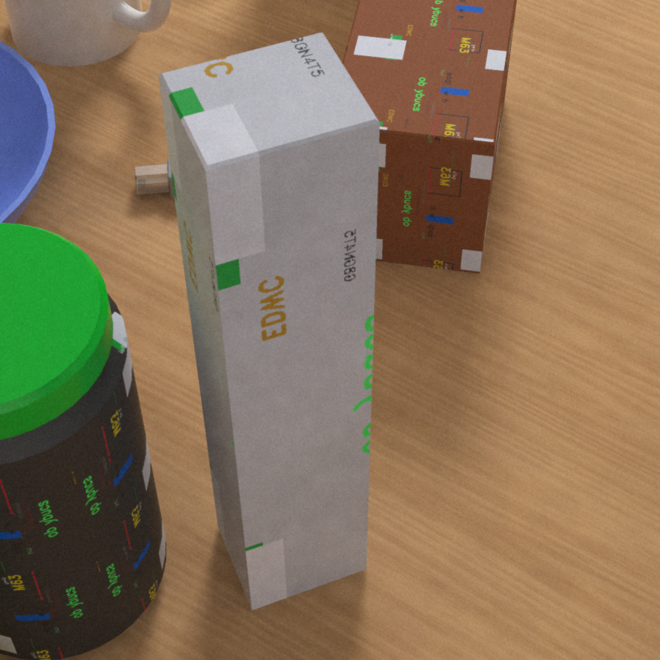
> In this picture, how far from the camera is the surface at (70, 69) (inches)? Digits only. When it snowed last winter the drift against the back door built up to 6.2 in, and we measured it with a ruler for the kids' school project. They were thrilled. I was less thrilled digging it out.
26.7
